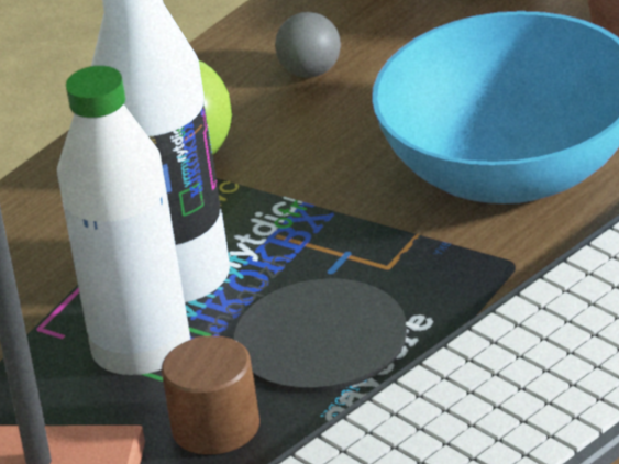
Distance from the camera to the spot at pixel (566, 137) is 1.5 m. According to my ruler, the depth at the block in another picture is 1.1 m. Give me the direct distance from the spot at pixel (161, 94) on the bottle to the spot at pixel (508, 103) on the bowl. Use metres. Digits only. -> 0.21
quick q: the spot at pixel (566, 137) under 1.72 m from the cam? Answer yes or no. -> yes
